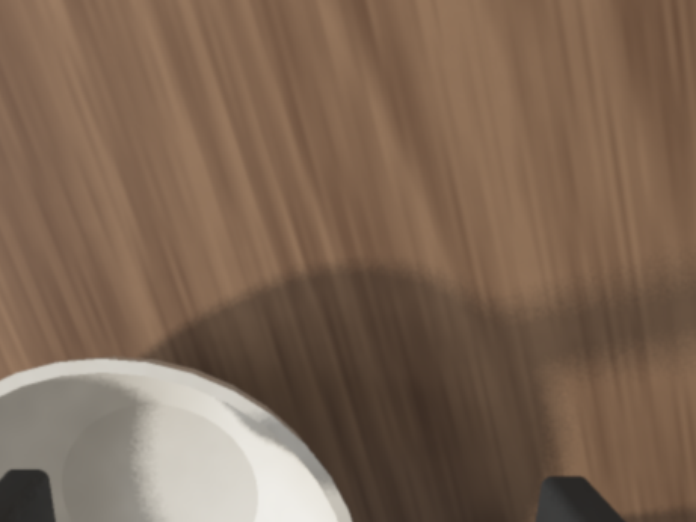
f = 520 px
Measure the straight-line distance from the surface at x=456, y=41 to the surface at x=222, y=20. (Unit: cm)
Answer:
5.4 centimetres
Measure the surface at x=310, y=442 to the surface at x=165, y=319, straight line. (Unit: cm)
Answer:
5.3 centimetres
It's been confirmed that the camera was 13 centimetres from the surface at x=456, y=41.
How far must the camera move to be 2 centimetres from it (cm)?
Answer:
11 centimetres
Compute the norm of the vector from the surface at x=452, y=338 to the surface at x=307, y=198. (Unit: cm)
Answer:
5.5 centimetres
